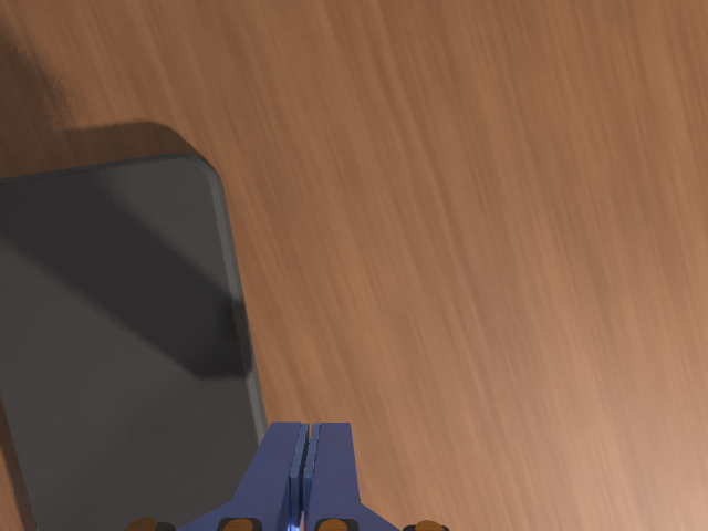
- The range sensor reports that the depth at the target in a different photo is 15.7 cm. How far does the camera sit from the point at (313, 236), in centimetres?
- about 12.2 cm
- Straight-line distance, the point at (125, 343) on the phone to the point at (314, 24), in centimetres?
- about 10.3 cm
